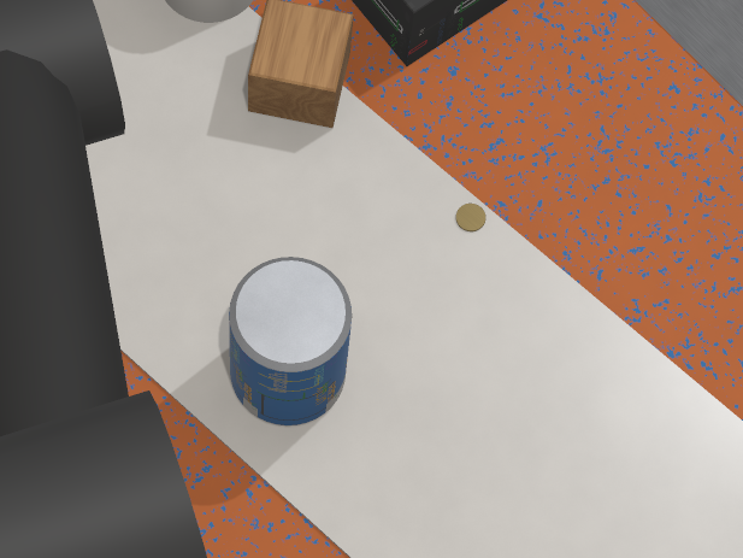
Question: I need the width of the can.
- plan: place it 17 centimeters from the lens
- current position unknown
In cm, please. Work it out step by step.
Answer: Depth: about 151.4 cm
Edges: (230, 341), (348, 341)
Size in pixels = 348 - 230 = 118 px
Focal length: about 2530 px
True size = depth * size in pixels / focal length = 151.4 * 118 / 2530 = 7.1 cm
